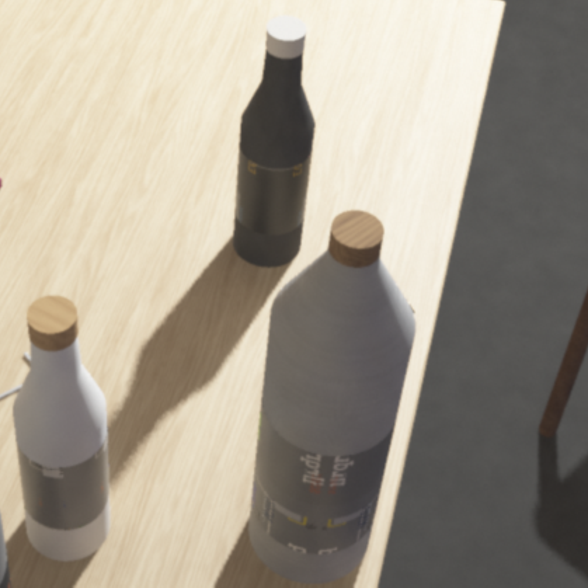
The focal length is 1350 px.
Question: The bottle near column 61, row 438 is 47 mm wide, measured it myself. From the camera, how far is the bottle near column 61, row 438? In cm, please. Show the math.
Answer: Physical span ~ 4.7 cm (your figure)
Edge pixels: (15, 430), (106, 425)
Apparent span = sqrt((106 - 15)**2 + (430 - 425)**2) = 91 px
Distance from the camera = focal length * physical span / apparent span = 1350 * 4.7 / 91 = 69.7 cm
